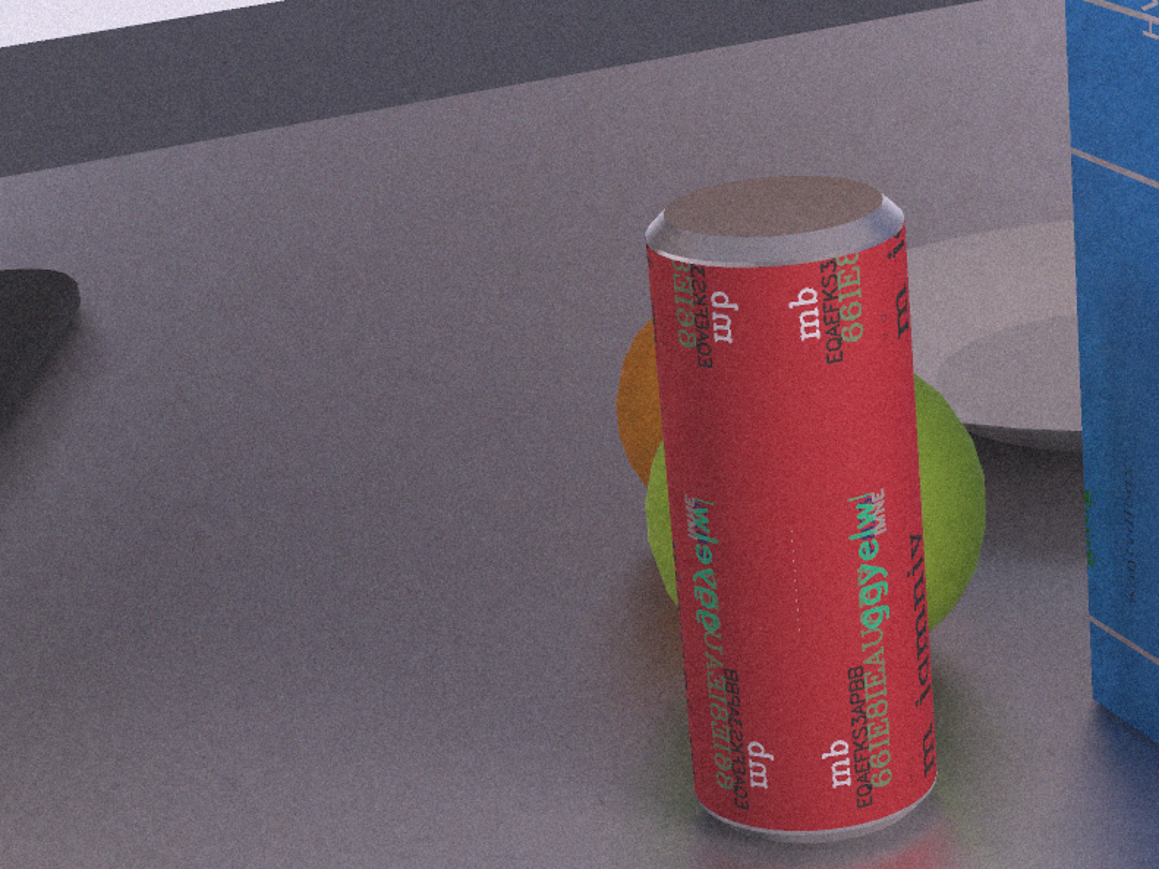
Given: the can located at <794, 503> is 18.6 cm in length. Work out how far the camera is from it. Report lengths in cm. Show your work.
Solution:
Physical span = 18.6 cm (your figure)
Edge pixels: (772, 176), (811, 842)
Apparent span = sqrt((811 - 772)^2 + (842 - 176)^2) = 667 px
Focal length: about 3280 px
Depth = focal length * physical span / apparent span = 3280 * 18.6 / 667 = 91.5 cm
